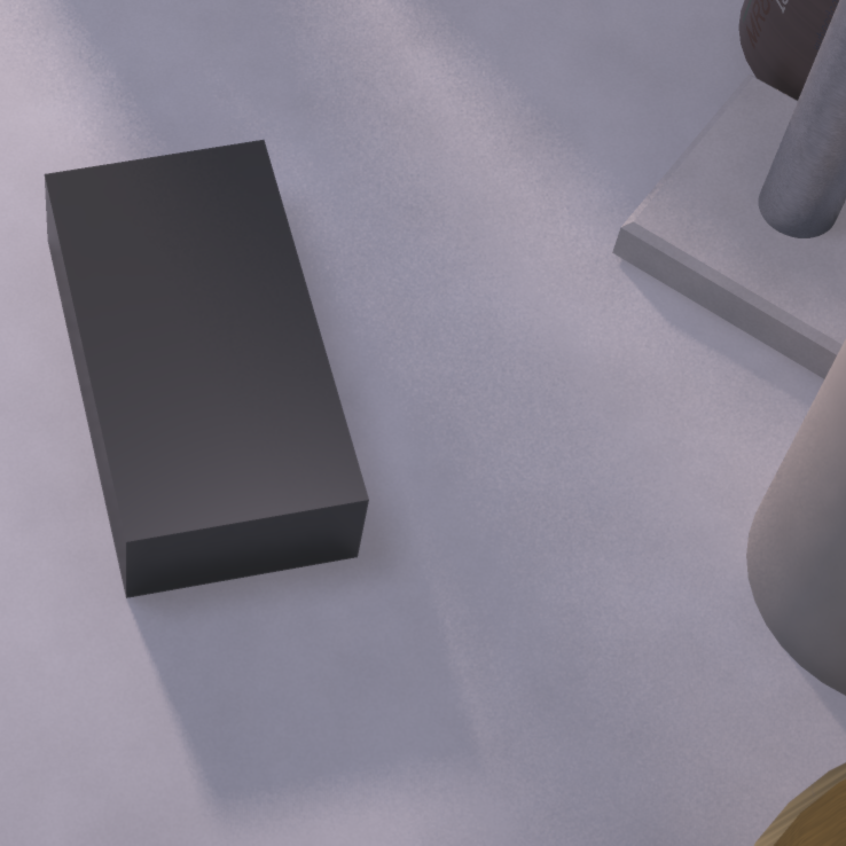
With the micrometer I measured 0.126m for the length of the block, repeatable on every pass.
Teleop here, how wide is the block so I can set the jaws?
0.068m
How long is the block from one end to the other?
0.126m end to end.
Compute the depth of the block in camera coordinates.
The camera is 0.597m from the block.
